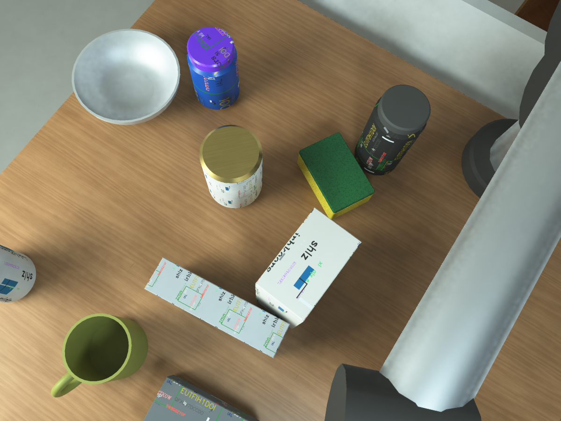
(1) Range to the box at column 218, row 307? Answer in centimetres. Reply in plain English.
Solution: About 52.5 cm from the camera.
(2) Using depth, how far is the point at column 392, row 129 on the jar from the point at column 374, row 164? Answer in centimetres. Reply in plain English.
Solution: 9.7 cm
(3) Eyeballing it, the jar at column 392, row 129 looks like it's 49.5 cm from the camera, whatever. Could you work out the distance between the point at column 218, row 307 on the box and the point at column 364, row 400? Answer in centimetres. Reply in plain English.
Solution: Just about 21.6 cm.
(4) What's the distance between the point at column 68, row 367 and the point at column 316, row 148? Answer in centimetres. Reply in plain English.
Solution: I get 39.3 cm.
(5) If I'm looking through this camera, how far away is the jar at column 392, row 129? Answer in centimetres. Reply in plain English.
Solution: Maybe 54.1 cm.
